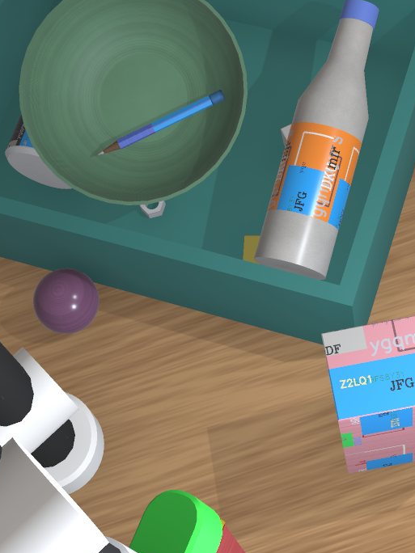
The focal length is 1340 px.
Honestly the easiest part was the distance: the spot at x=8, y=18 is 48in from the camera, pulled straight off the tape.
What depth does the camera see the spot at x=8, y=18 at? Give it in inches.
48in
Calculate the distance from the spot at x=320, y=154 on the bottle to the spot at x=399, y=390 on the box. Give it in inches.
8.5in
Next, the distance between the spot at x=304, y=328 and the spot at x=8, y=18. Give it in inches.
15.7in
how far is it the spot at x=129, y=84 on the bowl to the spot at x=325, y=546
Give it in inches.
17in
